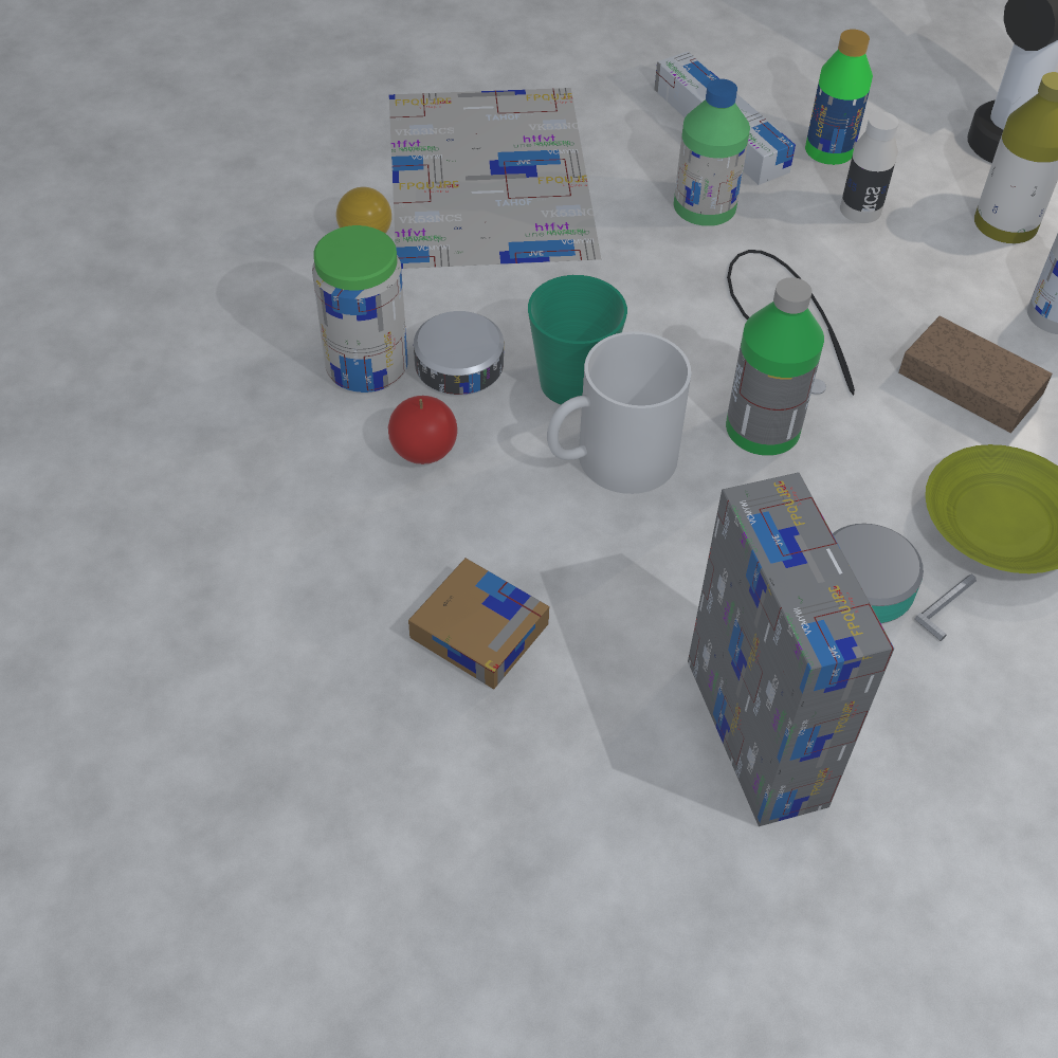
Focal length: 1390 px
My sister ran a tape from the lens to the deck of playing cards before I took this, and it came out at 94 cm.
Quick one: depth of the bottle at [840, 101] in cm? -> Looks like 146.9 cm.
